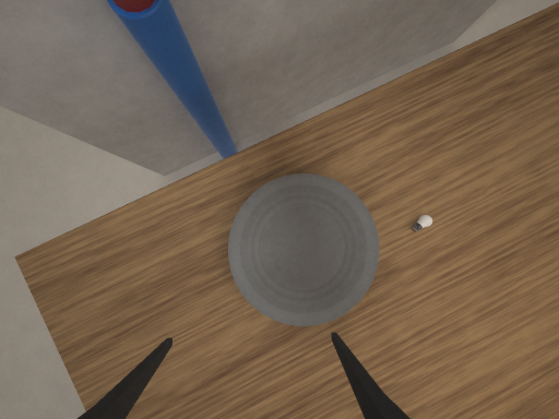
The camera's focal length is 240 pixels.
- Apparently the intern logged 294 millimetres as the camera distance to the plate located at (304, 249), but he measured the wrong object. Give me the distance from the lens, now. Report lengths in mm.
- Somewhere near 383 millimetres.
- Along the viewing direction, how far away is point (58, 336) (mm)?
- Its depth is about 364 millimetres.
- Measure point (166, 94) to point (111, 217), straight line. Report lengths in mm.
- Looks like 456 millimetres.
